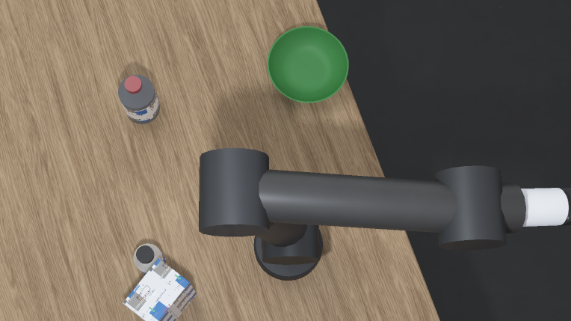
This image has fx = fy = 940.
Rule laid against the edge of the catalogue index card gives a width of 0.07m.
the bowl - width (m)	0.16
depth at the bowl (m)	1.86
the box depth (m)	1.55
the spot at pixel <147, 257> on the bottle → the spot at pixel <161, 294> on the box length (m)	0.09
